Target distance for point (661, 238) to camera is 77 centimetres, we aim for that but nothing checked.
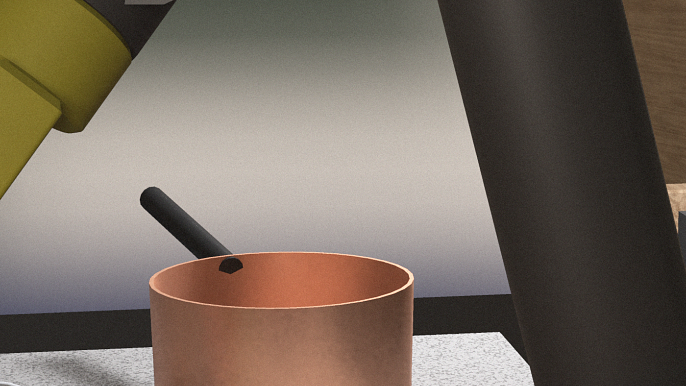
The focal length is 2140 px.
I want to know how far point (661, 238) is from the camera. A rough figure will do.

87 centimetres

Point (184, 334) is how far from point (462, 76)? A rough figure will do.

71 centimetres

